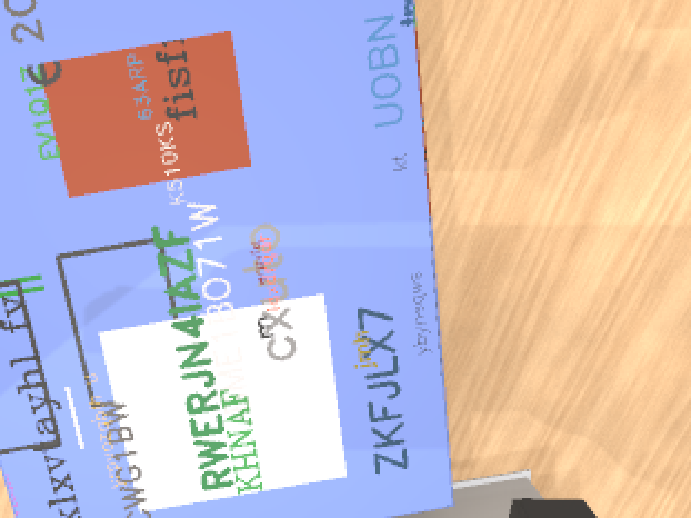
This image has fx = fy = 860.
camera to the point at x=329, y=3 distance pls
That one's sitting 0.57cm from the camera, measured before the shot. It looks closer to 20.9cm, so I'd double-check that 0.57cm.
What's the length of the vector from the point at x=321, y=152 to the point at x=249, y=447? 8.1cm.
